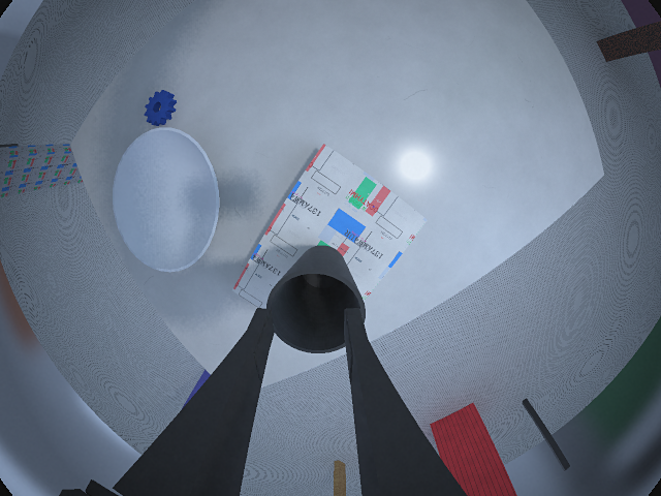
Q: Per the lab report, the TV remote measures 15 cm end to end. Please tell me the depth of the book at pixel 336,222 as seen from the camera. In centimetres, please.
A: 23 cm.
